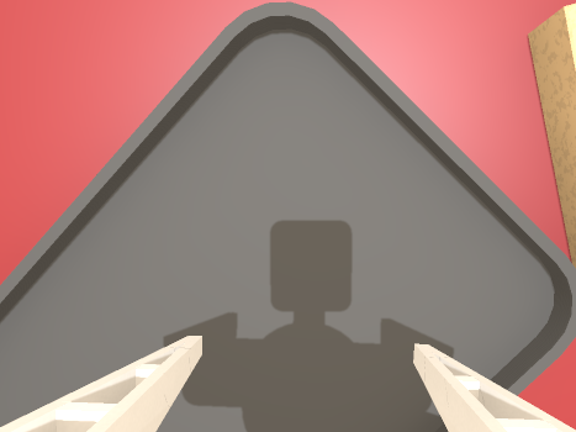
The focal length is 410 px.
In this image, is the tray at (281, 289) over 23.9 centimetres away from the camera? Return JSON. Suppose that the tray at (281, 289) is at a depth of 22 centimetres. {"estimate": false}
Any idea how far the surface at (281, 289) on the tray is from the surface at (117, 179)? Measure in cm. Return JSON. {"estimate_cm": 10.1}
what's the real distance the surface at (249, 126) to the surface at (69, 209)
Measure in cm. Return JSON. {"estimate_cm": 9.8}
